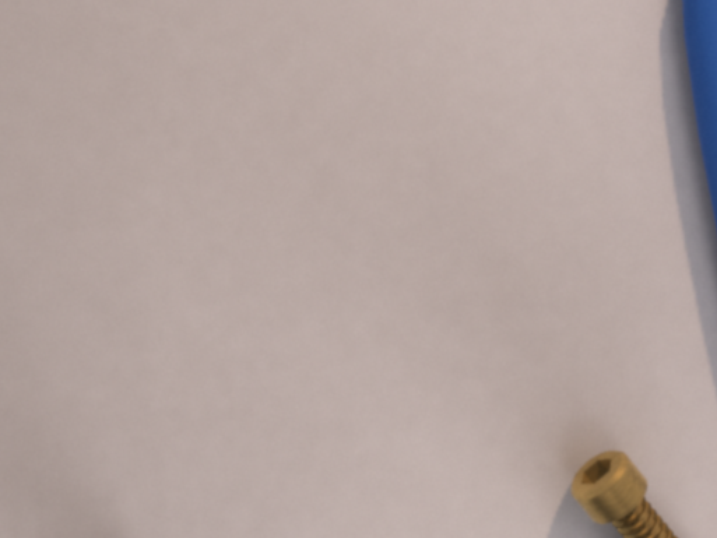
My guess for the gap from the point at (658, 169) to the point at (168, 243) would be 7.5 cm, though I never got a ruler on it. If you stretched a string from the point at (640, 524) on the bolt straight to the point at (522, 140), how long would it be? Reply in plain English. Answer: ~5.5 cm
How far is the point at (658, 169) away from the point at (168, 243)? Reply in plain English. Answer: The distance is about 6.9 cm.
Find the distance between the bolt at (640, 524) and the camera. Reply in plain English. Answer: Maybe 9.9 cm.
